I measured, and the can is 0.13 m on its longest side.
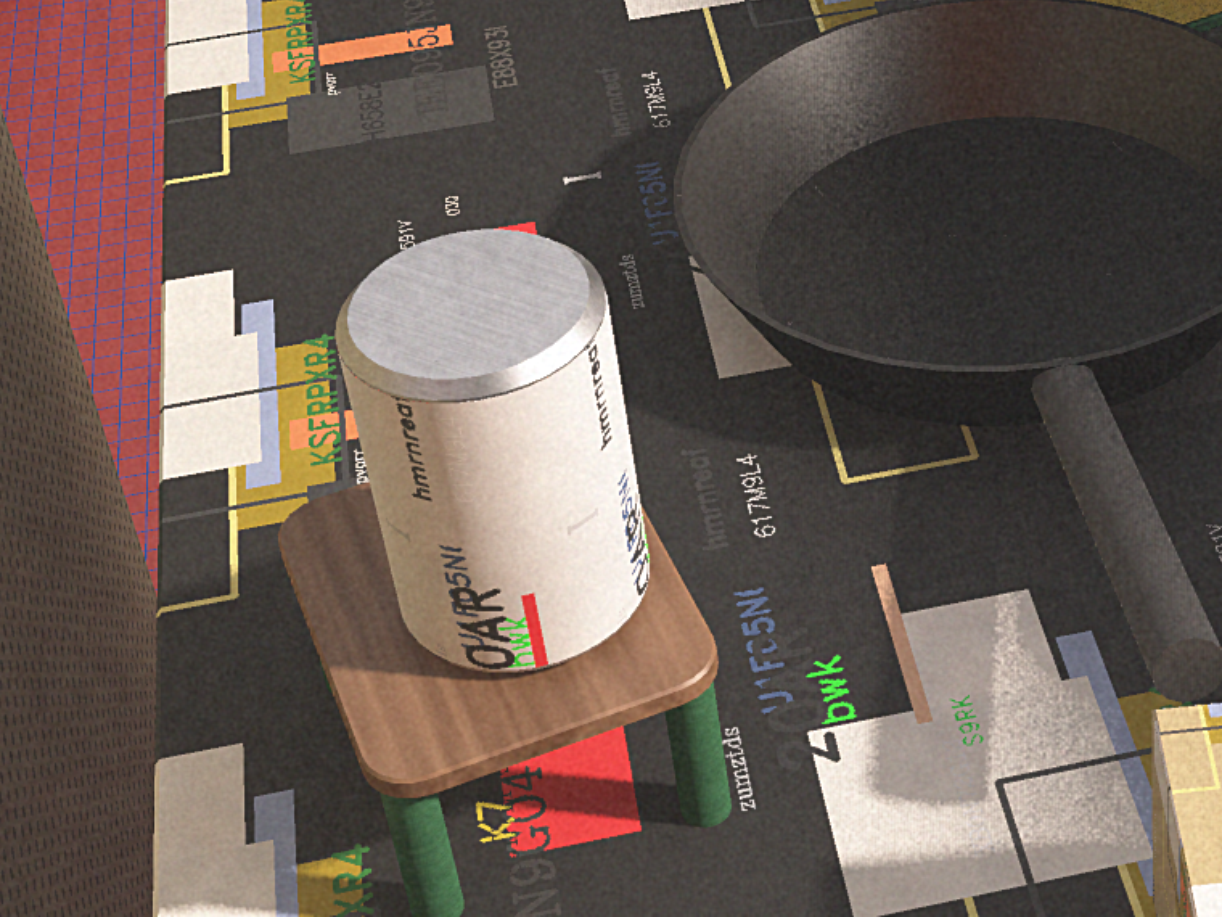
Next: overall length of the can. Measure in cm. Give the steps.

Real size ≈ 13.0 cm (your figure)
So the length is 13.0 cm.
